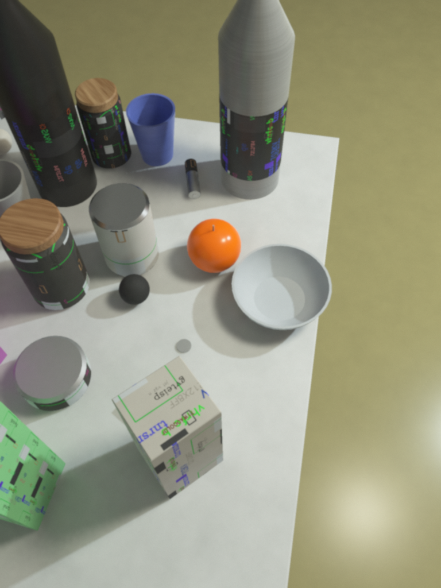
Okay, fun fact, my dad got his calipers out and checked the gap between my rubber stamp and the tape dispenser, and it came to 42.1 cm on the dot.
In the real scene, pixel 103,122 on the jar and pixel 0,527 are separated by 52.1 cm, point to point.
